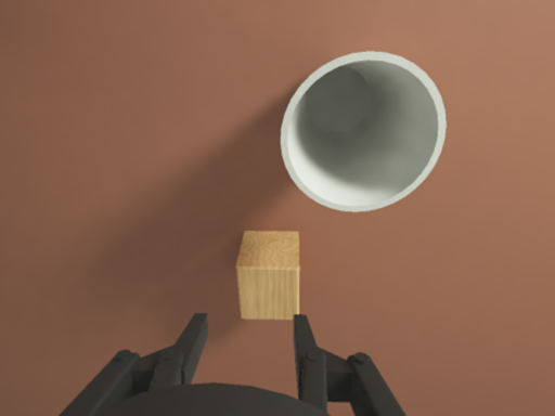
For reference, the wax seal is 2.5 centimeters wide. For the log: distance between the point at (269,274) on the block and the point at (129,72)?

16.8 centimeters

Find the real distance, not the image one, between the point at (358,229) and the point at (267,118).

11.5 centimeters

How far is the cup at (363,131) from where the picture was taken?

22.6 centimeters

